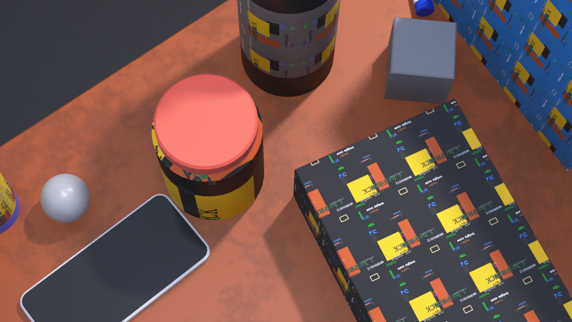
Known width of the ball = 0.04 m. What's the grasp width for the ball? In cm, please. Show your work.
Physical size = 4.0 cm, as given
No estimate is needed, so the answer is 4.0 cm.
